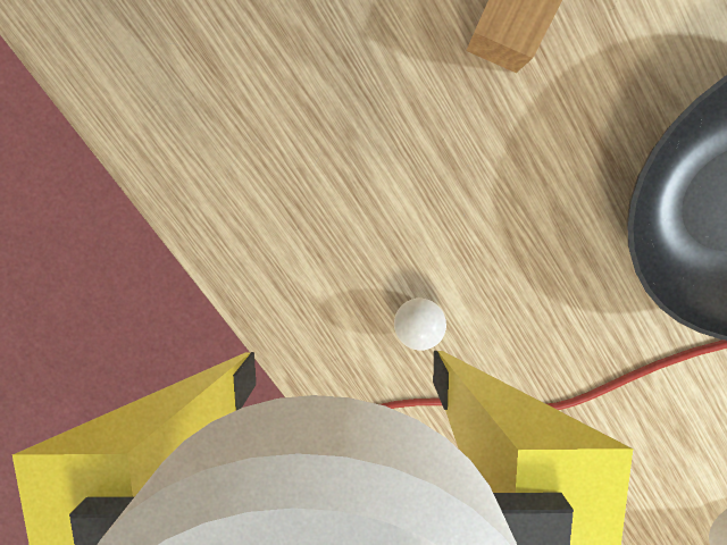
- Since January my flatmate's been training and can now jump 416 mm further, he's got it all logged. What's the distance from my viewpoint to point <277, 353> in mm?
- 328 mm.
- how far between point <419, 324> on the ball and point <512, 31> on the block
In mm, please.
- 186 mm.
